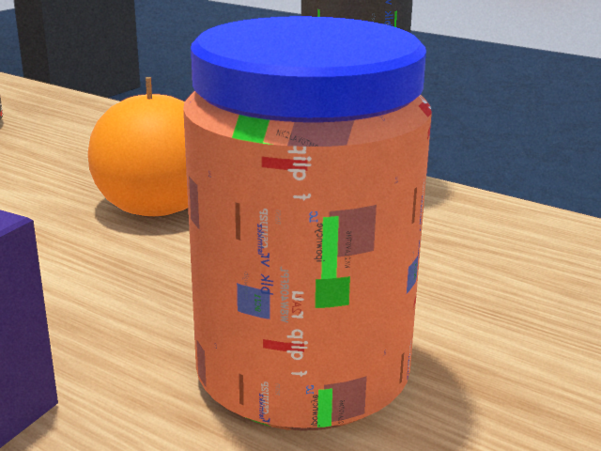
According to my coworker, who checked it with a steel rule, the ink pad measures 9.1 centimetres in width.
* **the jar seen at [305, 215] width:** 7.1 centimetres.
